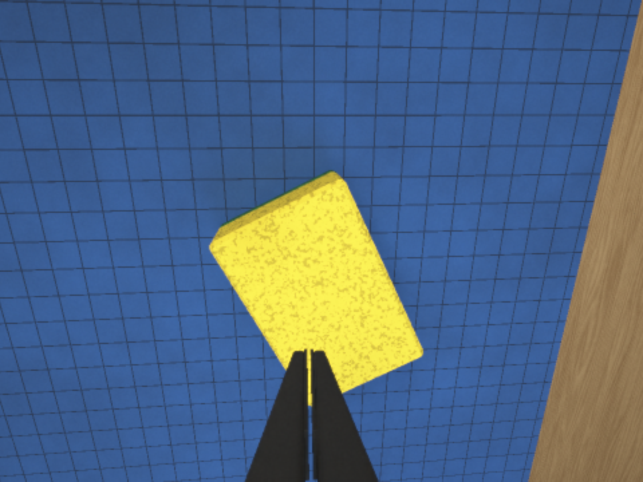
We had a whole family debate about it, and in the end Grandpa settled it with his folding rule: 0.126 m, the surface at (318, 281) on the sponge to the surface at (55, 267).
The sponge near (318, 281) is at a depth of 0.159 m.
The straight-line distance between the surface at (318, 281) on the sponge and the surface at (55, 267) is 0.126 m.
